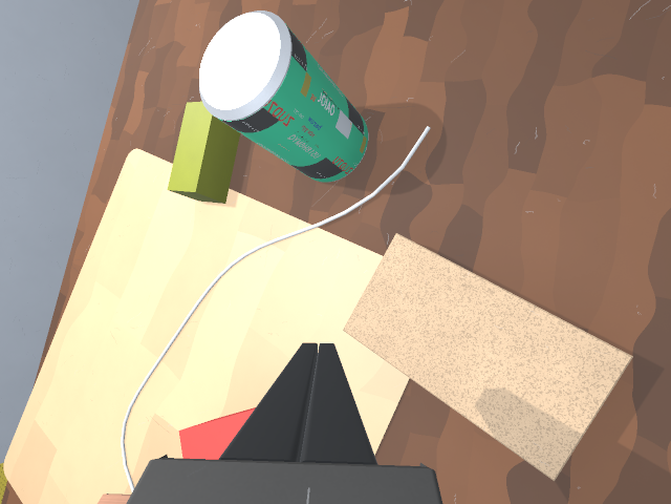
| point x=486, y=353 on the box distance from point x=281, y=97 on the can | 0.184 metres |
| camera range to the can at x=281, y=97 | 0.213 metres |
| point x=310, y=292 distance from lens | 0.312 metres |
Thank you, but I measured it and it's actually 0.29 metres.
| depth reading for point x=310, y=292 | 0.29 metres |
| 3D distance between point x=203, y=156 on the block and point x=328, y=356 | 0.237 metres |
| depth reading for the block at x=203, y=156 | 0.313 metres |
